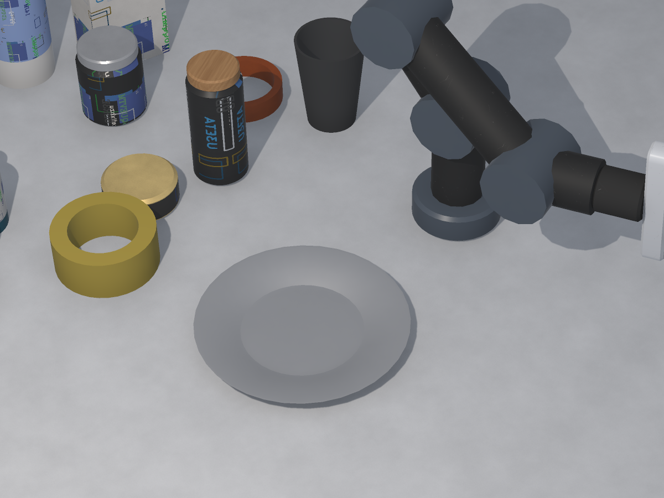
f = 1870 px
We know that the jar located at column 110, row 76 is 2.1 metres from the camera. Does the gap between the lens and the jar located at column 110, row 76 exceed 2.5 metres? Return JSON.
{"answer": false}
